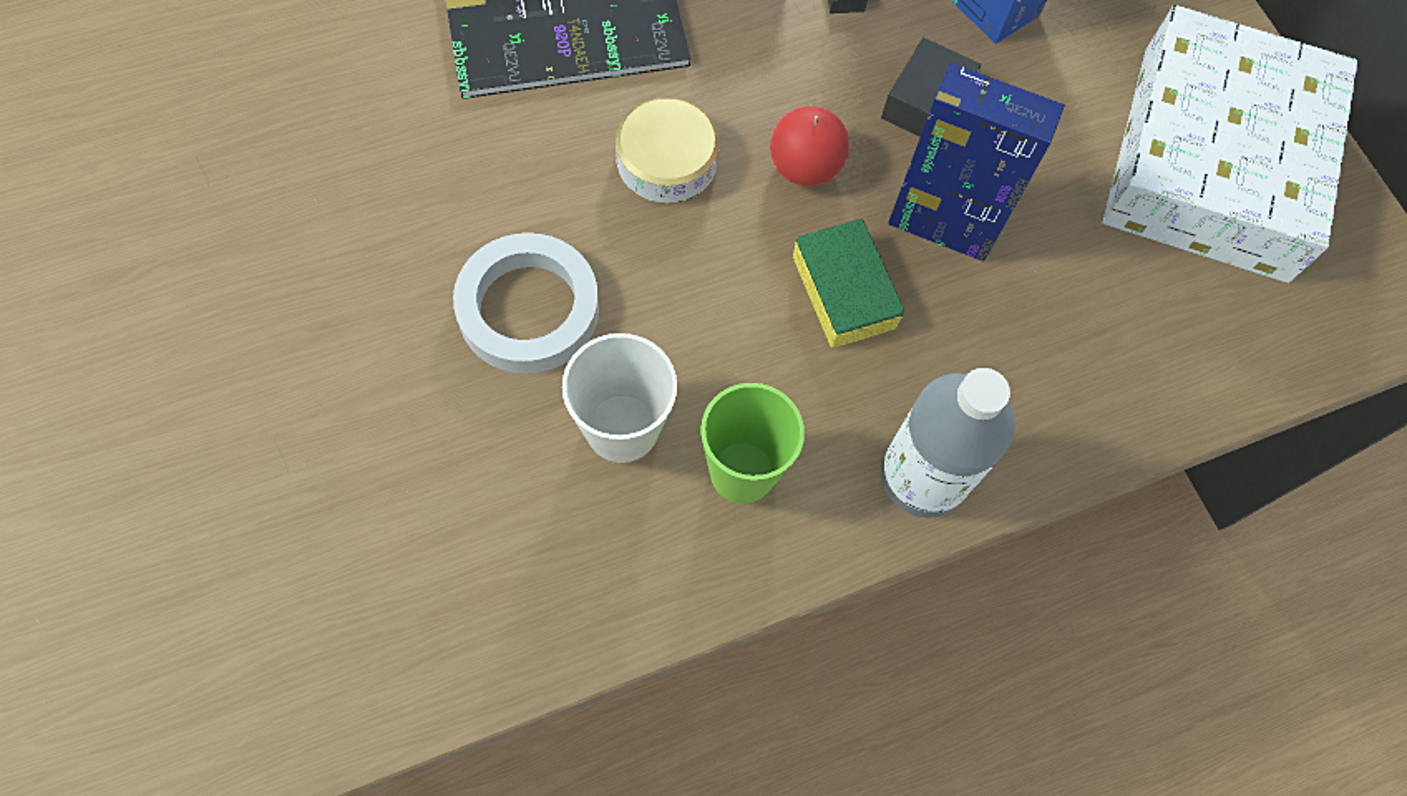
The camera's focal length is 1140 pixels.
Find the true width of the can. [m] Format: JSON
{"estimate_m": 0.082}
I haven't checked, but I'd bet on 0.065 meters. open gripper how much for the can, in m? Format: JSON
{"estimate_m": 0.082}
